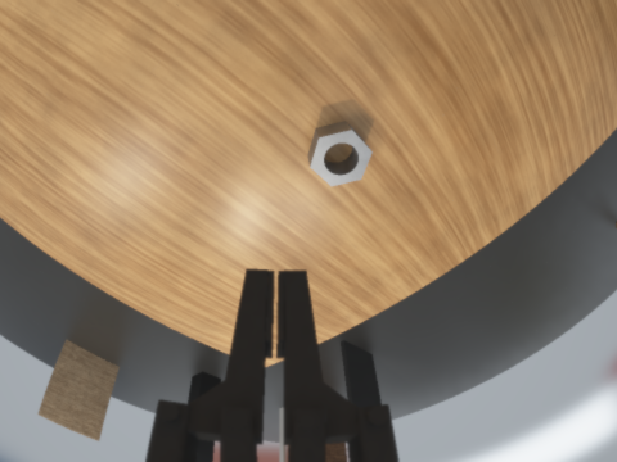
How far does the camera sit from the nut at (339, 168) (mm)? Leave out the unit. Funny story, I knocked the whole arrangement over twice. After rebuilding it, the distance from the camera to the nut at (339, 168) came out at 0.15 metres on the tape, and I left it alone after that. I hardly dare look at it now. 150
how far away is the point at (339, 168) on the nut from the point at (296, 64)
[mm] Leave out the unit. 58
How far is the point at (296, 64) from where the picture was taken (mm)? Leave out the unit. 121
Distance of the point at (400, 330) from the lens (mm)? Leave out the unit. 1373
